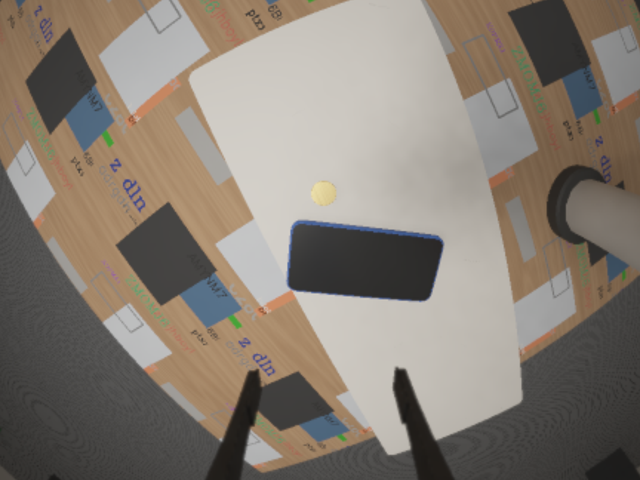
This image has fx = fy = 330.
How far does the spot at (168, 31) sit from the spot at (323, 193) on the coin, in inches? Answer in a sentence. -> Taking depth into account, the spot at (323, 193) on the coin and the spot at (168, 31) are 8.7 in apart.
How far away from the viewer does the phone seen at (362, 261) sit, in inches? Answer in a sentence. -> The phone seen at (362, 261) has a depth from the camera of 12.5 in.
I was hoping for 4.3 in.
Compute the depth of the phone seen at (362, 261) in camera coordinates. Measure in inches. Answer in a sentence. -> Relative to the camera, the phone seen at (362, 261) sits at a depth of 12.5 in.
